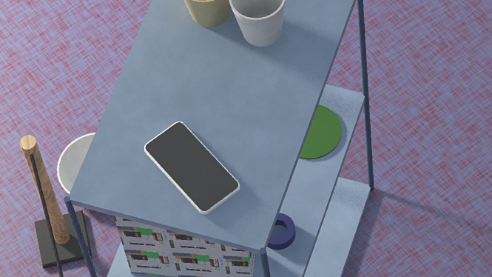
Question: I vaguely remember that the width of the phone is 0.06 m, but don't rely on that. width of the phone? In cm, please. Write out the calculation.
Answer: Distance from the camera ~ 273.4 cm
Opposite edges: (173, 184), (210, 151)
Apparent span = sqrt((210 - 173)**2 + (184 - 151)**2) = 50 px
Focal length ~ 1910 px
Real span = distance from the camera * apparent span / focal length = 273.4 * 50 / 1910 = 7.2 cm
